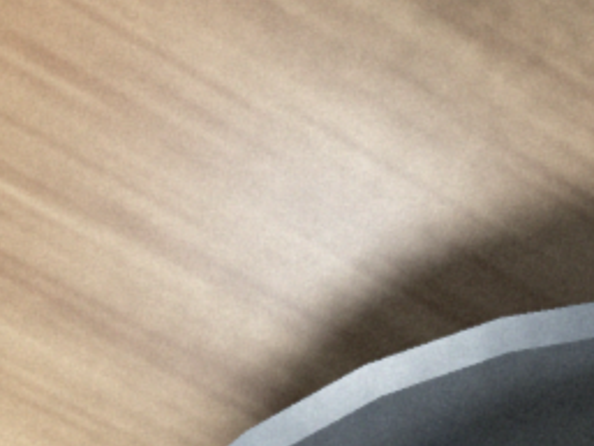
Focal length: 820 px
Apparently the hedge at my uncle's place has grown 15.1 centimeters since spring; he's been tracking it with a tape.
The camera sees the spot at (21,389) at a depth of 11.3 centimeters.
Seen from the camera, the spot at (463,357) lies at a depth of 6.5 centimeters.
